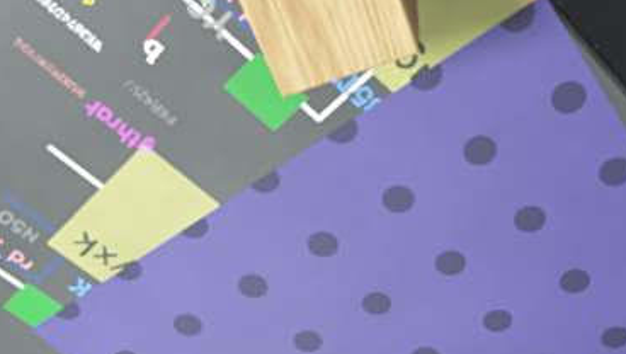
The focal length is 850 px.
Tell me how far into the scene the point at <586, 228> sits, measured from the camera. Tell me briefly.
Maybe 44.3 centimeters.
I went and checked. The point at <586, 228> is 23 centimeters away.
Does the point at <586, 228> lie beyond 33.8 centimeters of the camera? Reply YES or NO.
NO
